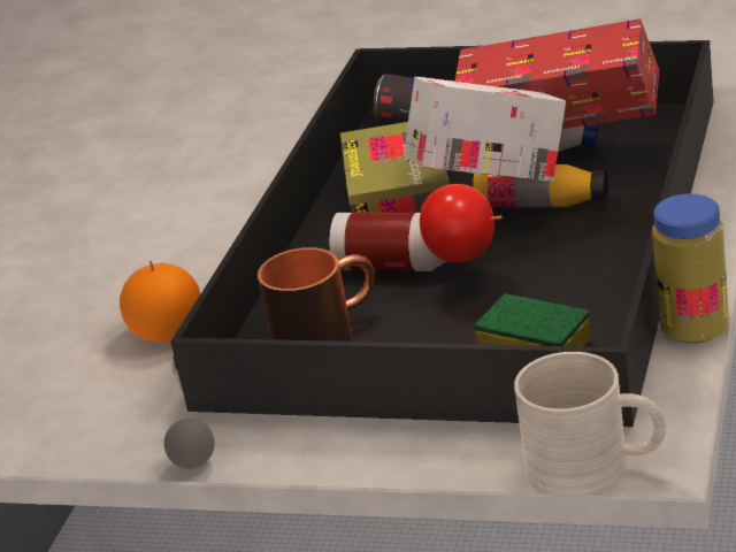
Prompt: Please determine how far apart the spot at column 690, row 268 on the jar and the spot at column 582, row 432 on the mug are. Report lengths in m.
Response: I'd say 0.22 metres.

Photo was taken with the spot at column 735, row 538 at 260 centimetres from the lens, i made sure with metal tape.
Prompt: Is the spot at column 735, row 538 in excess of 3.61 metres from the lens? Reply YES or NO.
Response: NO.

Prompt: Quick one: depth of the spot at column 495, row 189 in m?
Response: The depth is 1.83 metres.

